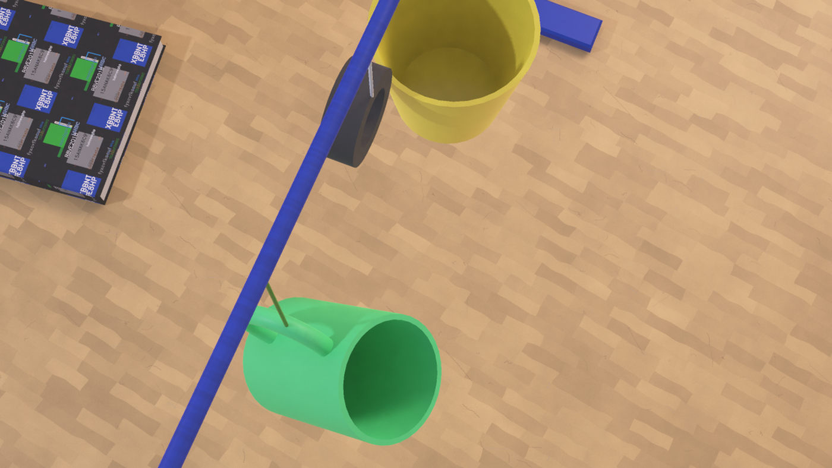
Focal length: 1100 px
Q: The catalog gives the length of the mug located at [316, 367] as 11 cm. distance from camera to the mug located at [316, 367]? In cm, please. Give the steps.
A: True size ≈ 11.0 cm (from the question)
Opposite edges: (243, 355), (439, 387)
Size in pixels = sqrt((439 - 243)^2 + (387 - 355)^2) = 199 px
Distance from the camera = focal length * true size / size in pixels = 1100 * 11.0 / 199 = 60.8 cm
